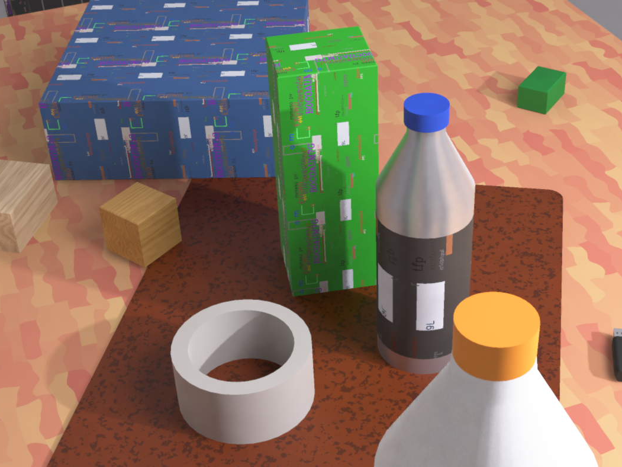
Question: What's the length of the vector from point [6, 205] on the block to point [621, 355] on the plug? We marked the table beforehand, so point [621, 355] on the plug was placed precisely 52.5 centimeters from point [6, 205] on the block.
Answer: 52.5 centimeters

